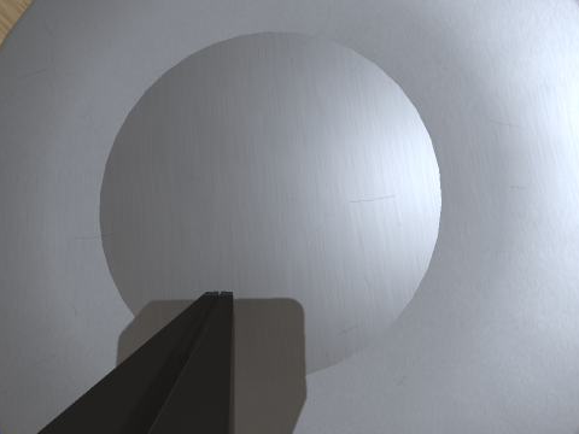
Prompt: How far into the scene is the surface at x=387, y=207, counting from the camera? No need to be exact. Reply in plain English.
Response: I'd estimate 0.12 m.

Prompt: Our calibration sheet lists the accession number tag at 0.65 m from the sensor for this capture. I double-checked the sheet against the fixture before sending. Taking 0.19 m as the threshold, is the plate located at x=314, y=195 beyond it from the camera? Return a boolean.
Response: False

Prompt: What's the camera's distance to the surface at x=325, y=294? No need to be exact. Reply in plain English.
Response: Its depth is about 0.12 m.

